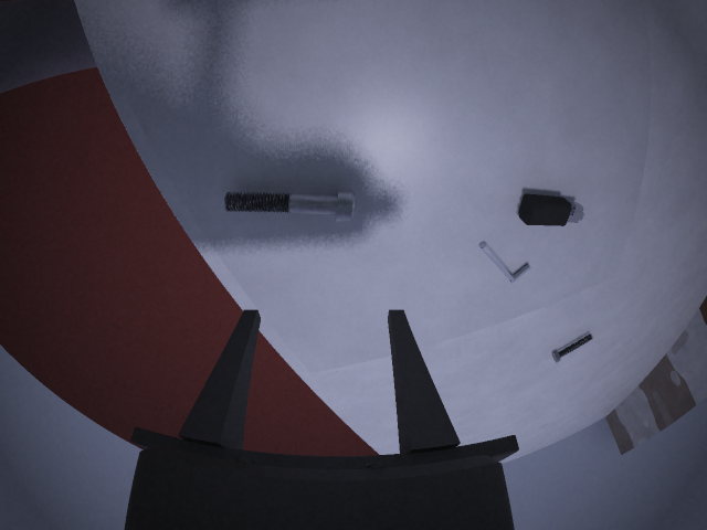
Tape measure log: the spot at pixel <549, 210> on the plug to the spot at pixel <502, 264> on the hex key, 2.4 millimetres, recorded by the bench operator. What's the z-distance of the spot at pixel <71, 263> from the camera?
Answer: The spot at pixel <71, 263> sits about 951 millimetres away.
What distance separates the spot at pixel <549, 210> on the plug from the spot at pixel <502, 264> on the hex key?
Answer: I think there's been a mix-up: it looks like 50 millimetres, not 2.4 millimetres.
